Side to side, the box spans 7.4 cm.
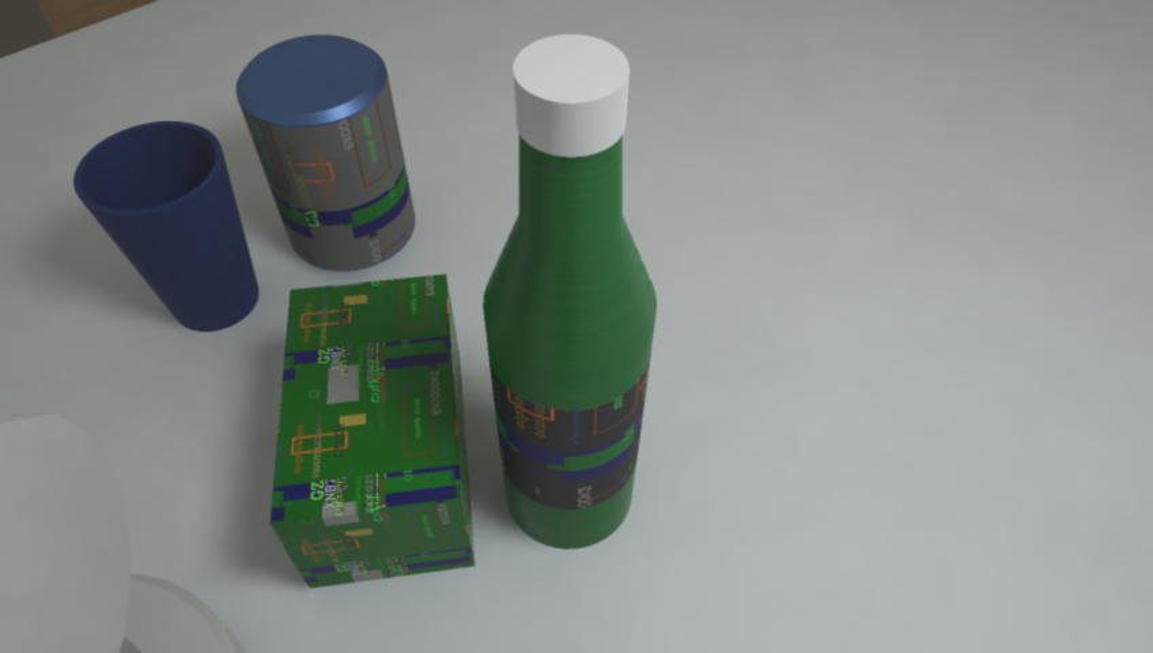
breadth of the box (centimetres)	7.4
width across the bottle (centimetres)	5.6
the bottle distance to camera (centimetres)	25.6
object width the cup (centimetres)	6.1
